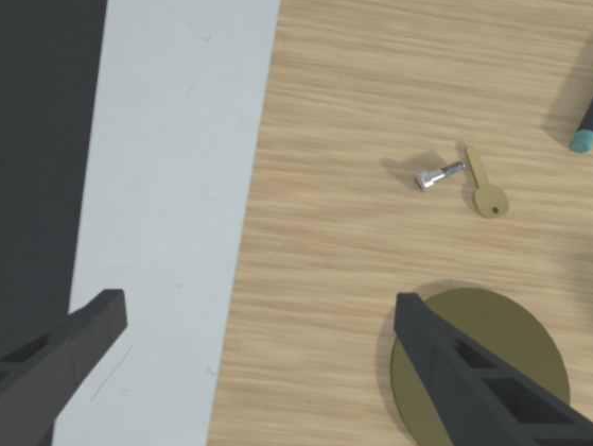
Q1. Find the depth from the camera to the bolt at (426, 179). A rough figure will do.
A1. Measured from the camera, the bolt at (426, 179) is 22 cm away.

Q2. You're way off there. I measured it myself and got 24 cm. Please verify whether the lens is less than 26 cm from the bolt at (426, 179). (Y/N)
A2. Y

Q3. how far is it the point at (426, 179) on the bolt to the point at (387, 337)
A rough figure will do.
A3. Straight-line distance, the point at (426, 179) on the bolt to the point at (387, 337): 10 cm.

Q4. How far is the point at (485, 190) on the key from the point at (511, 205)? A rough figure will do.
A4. The straight-line distance between the point at (485, 190) on the key and the point at (511, 205) is 2 cm.

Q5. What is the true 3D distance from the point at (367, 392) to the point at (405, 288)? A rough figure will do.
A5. The point at (367, 392) and the point at (405, 288) are 6 cm apart.

